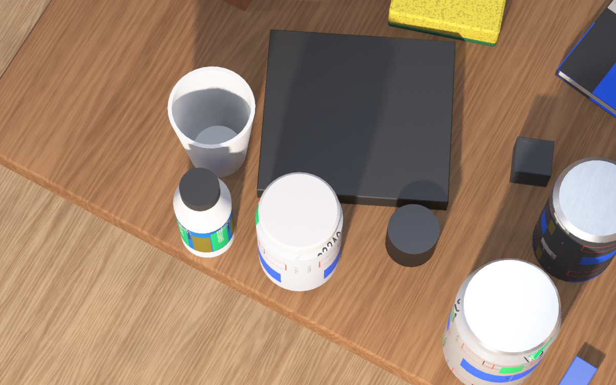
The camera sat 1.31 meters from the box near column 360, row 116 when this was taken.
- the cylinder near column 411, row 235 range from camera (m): 1.26
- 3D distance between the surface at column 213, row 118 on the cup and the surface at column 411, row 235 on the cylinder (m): 0.19
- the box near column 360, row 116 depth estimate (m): 1.31
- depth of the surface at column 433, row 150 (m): 1.3
